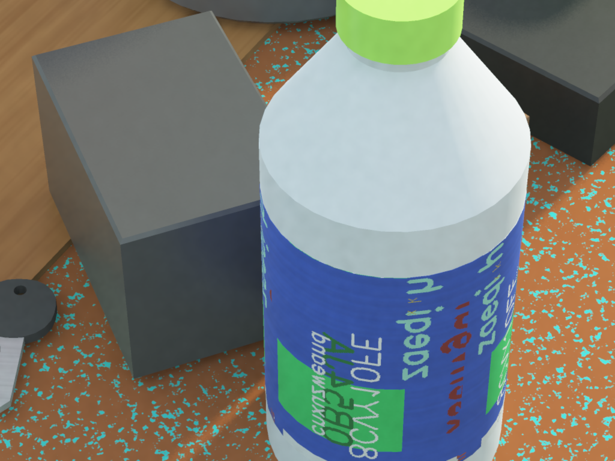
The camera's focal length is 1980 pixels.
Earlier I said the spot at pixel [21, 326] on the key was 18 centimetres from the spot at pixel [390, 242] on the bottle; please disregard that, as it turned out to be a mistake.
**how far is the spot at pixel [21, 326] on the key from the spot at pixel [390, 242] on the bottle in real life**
16.1 centimetres

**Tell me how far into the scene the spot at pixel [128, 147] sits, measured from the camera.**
56.8 centimetres

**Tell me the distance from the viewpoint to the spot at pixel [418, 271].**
48.3 centimetres

